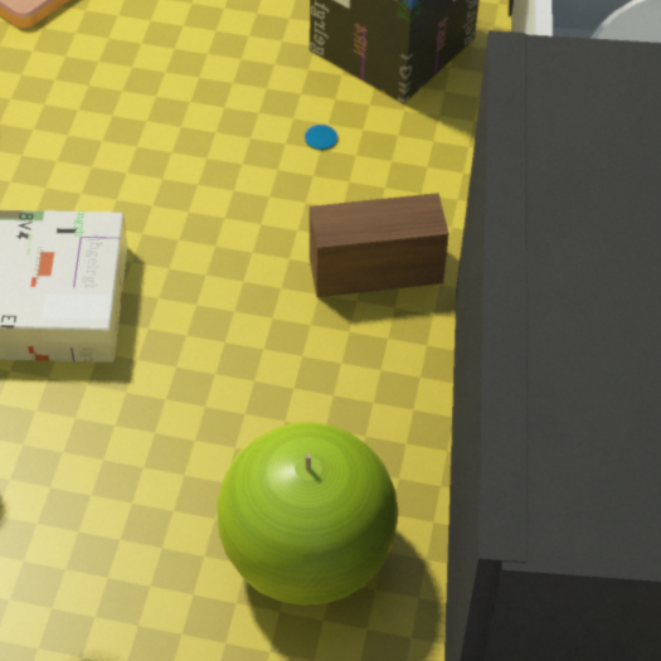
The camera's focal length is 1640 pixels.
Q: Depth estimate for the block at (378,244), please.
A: 854 millimetres
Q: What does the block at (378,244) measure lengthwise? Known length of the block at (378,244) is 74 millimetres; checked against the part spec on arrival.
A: 74 millimetres
